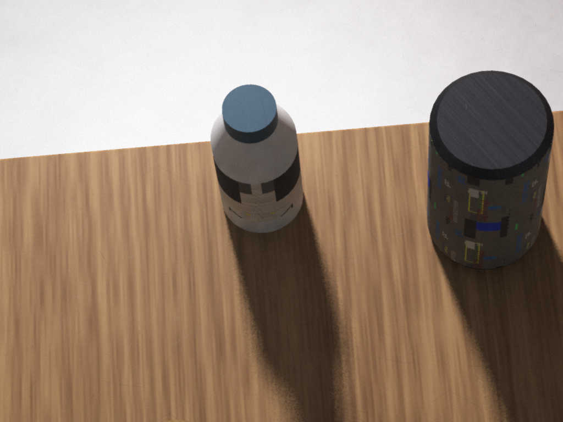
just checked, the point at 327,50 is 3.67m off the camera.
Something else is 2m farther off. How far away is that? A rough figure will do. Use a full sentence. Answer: It works out to 5.67m.
